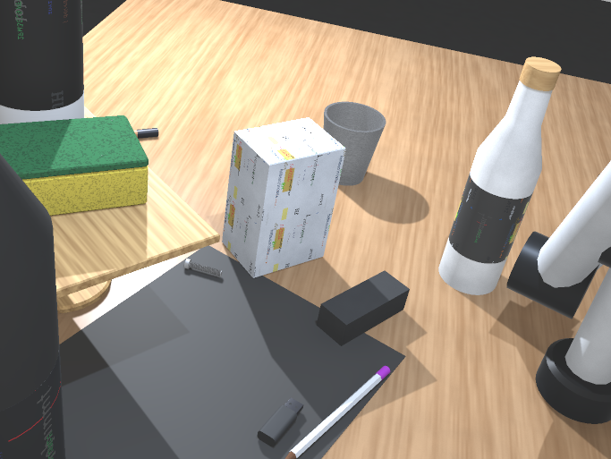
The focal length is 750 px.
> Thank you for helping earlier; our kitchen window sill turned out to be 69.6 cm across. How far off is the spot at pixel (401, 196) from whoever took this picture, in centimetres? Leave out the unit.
86.4
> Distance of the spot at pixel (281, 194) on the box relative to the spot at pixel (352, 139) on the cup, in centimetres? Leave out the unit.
18.5
